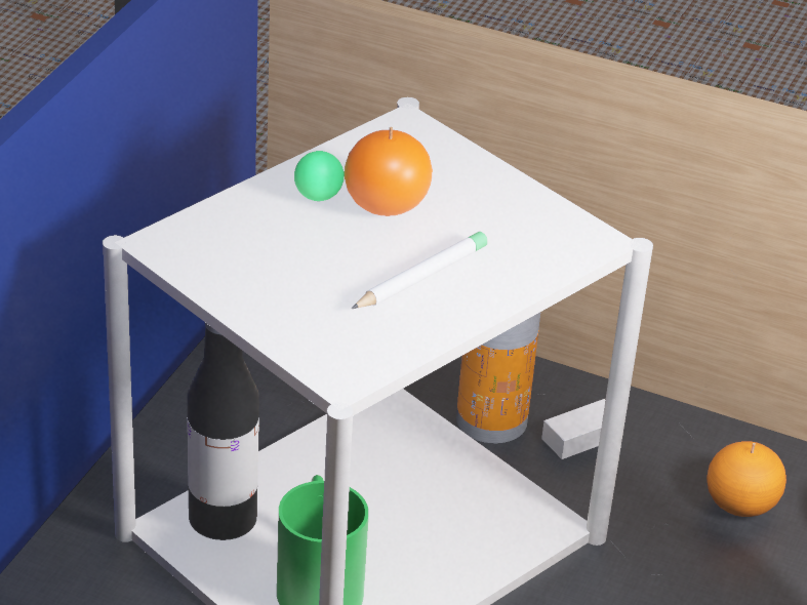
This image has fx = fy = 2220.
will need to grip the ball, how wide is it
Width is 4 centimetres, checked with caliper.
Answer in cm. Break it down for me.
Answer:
True span ≈ 4.0 cm (from the question)
So the width is 4.0 cm.
